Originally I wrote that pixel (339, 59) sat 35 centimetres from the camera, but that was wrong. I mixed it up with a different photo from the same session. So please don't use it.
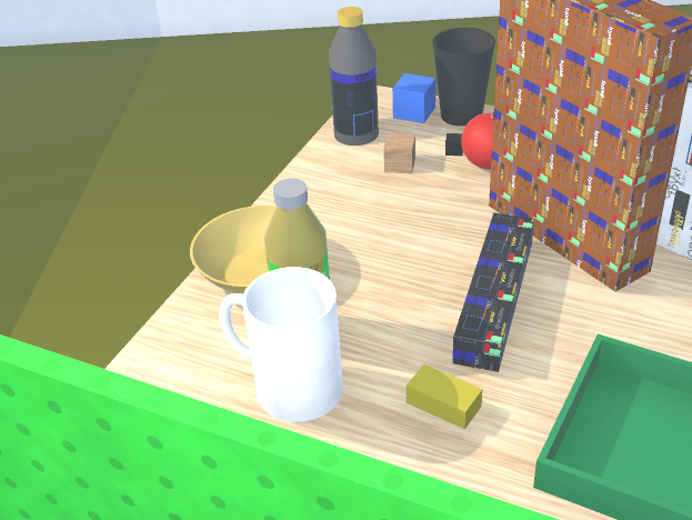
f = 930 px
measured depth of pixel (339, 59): 113 centimetres
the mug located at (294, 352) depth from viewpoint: 79 centimetres
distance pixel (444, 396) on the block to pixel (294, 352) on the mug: 14 centimetres
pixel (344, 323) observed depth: 94 centimetres
